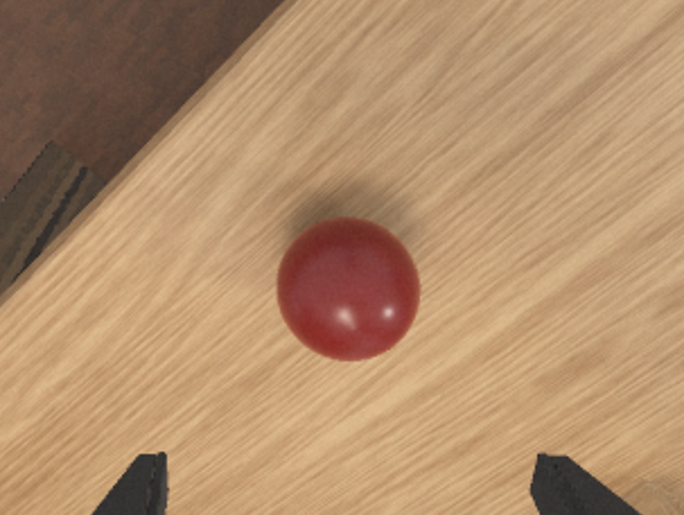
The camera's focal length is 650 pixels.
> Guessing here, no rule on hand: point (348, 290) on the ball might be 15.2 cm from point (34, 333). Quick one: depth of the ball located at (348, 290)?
~23.7 cm.
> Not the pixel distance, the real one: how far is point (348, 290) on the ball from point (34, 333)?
~15.8 cm.
